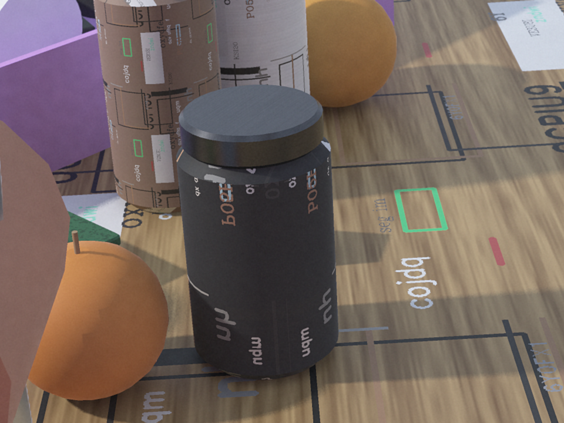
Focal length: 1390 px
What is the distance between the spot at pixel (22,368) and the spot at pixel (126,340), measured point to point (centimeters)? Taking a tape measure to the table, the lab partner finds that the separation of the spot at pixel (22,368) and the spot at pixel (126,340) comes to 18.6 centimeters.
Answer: The answer is 18.6 centimeters.
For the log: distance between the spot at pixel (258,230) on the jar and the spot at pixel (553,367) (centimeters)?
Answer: It comes to 16.9 centimeters.
